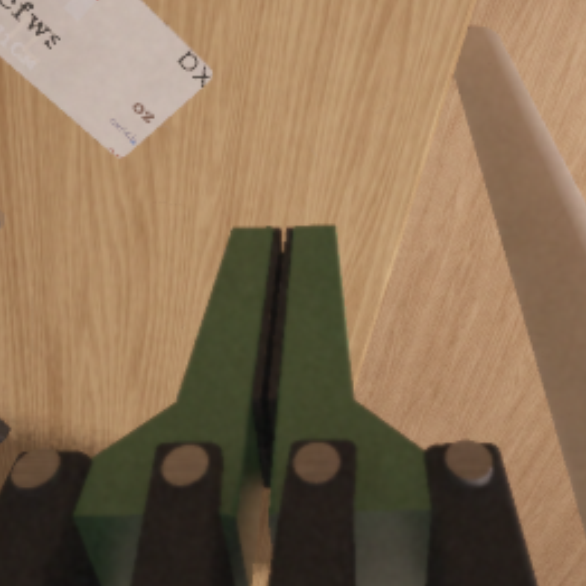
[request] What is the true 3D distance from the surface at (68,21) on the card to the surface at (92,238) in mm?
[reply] Measured point to point, the surface at (68,21) on the card and the surface at (92,238) are 93 millimeters apart.
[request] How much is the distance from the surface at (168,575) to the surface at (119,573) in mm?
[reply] A string stretched from the surface at (168,575) to the surface at (119,573) would measure 18 millimeters.
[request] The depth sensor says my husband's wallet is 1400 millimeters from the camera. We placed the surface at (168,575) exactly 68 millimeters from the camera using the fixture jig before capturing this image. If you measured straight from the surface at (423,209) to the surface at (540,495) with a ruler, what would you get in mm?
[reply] The surface at (423,209) and the surface at (540,495) are 1026 millimeters apart.
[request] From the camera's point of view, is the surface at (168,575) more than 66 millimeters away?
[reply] Yes
